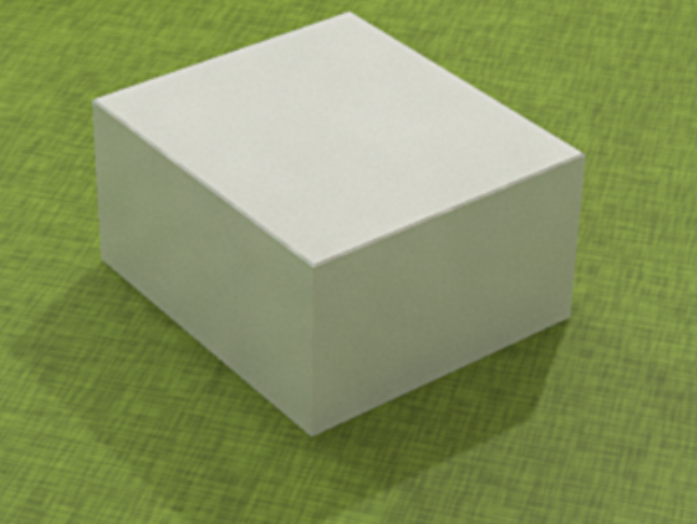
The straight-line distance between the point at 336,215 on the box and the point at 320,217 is 0.005 m.
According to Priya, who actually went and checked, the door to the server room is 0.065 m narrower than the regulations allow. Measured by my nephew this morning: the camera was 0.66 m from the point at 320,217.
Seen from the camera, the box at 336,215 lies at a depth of 0.661 m.
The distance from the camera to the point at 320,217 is 0.66 m.
